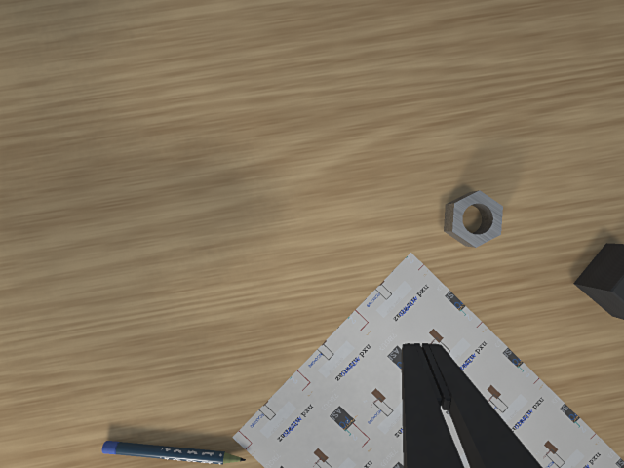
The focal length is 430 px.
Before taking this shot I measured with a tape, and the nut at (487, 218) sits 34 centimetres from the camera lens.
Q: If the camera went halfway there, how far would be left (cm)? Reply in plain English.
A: Going by the figure you gave, it's 17 centimetres.
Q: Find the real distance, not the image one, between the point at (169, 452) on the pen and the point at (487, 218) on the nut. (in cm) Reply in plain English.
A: 31 centimetres
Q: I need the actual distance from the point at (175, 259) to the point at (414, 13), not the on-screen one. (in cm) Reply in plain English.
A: 28 centimetres
